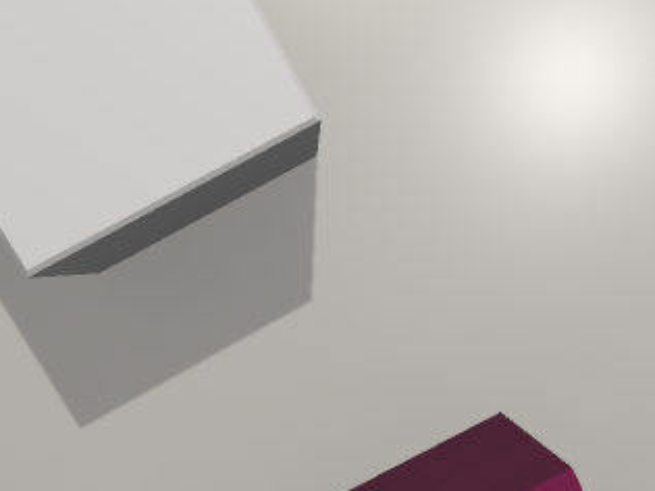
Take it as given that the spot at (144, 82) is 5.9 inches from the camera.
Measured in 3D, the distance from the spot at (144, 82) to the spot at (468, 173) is 3.2 inches.
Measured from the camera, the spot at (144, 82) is 5.9 inches away.
